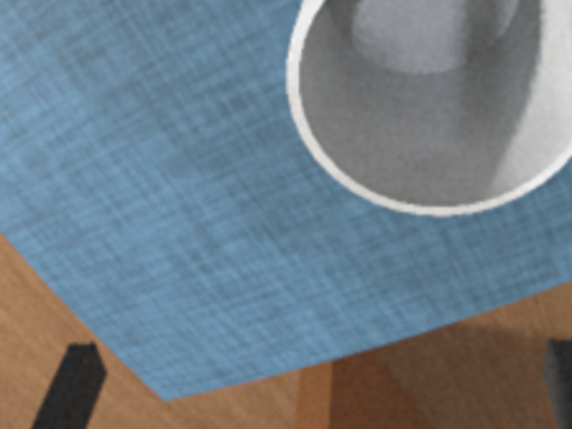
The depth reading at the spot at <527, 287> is 0.32 metres.
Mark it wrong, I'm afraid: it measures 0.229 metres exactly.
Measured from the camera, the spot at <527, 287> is 0.229 metres away.
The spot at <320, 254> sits 0.228 metres from the camera.
